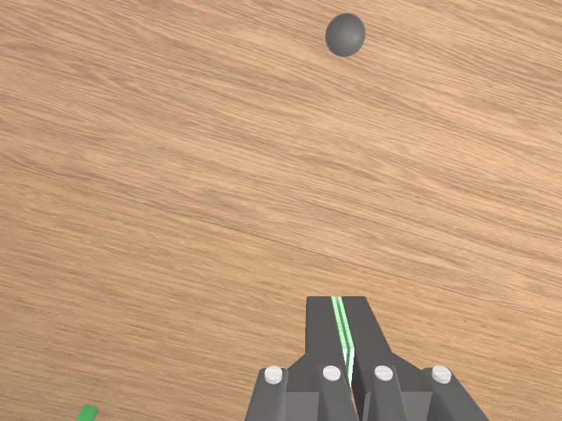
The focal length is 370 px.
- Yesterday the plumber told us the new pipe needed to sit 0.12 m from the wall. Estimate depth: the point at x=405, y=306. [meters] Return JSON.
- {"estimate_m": 1.288}
